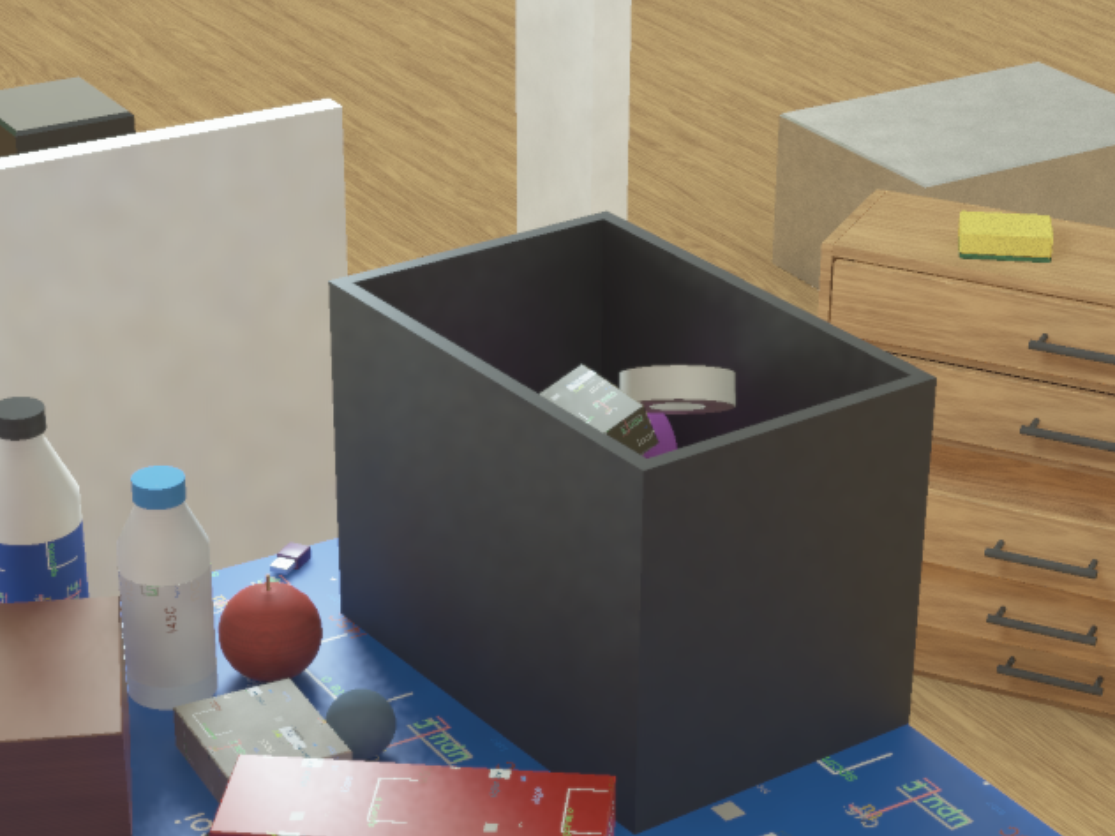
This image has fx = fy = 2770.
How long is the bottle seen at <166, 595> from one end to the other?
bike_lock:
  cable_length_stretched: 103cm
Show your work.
Depth: about 157.3 cm
Edges: (157, 466), (174, 707)
Size in the image = sqrt((174 - 157)^2 + (707 - 466)^2) = 242 px
Real size = depth * size in the image / focal length = 157.3 * 242 / 2770 = 13.7 cm
